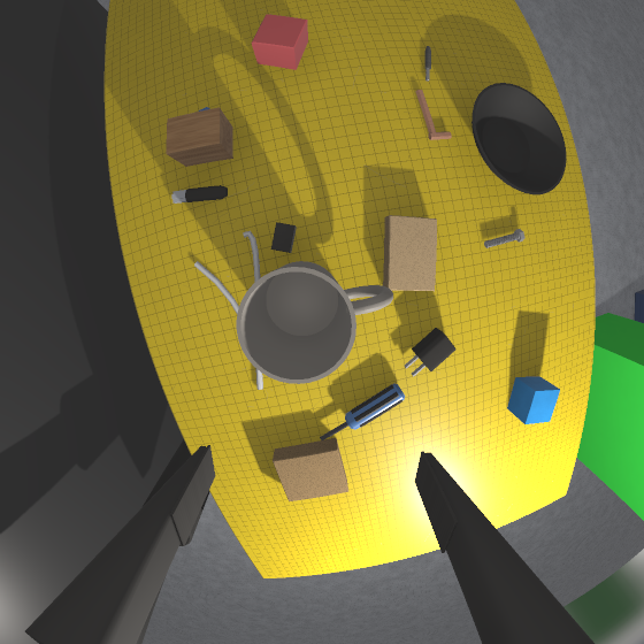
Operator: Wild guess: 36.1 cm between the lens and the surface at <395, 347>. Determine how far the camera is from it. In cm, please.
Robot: 32.3
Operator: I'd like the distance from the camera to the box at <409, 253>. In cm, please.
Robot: 28
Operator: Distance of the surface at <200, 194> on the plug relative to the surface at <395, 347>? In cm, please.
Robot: 25
